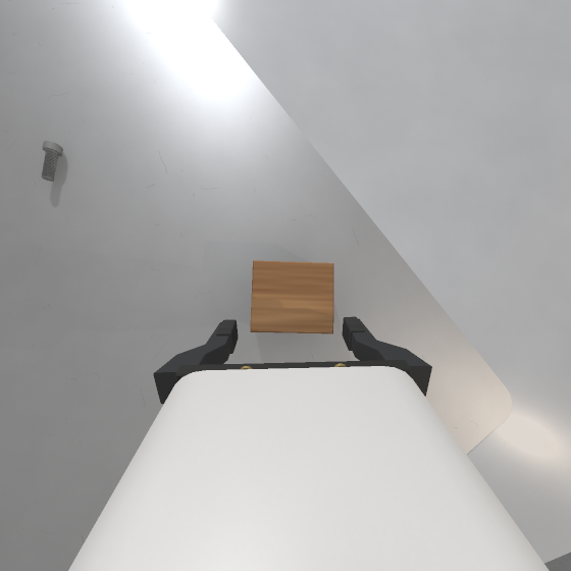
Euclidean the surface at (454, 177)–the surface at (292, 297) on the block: 14.5 cm.
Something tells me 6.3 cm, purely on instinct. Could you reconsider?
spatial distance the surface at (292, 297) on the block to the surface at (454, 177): 14.5 cm.
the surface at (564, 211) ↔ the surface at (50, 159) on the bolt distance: 34.3 cm.
